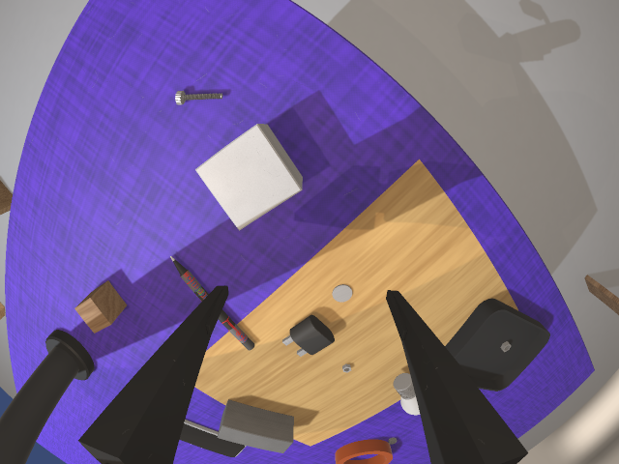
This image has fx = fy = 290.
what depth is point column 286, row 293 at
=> 27.7 centimeters.
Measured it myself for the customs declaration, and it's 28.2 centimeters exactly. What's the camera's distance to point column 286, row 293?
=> 28.2 centimeters.
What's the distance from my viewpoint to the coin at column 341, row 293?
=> 28.1 centimeters.
